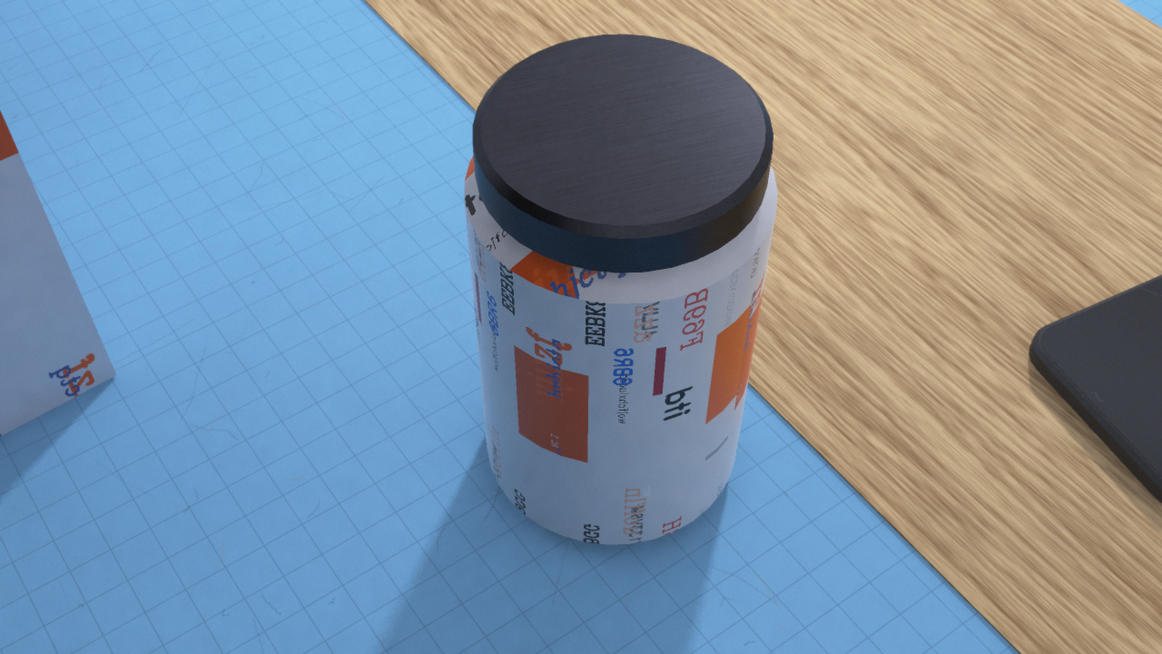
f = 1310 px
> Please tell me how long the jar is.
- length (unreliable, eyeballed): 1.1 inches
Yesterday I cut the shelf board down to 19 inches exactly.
That's around 5.6 inches.
